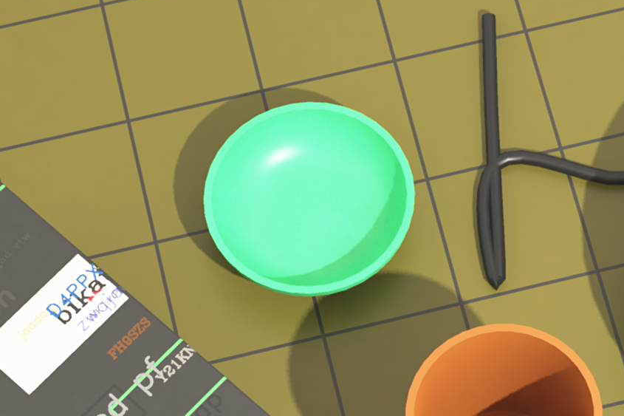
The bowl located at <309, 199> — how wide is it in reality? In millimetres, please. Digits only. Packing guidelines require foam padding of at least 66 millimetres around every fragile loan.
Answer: 86
